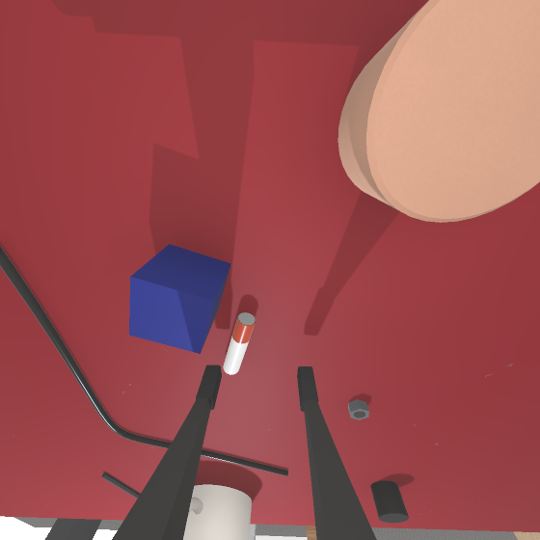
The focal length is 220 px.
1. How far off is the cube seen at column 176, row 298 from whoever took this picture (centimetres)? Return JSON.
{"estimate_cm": 8.5}
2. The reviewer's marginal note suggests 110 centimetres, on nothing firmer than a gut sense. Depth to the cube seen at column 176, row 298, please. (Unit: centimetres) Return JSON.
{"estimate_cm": 8.5}
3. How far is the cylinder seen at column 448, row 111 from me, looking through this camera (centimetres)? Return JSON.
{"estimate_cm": 5}
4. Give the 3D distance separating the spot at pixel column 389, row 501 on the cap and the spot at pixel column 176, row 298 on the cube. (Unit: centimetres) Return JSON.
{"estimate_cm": 28.9}
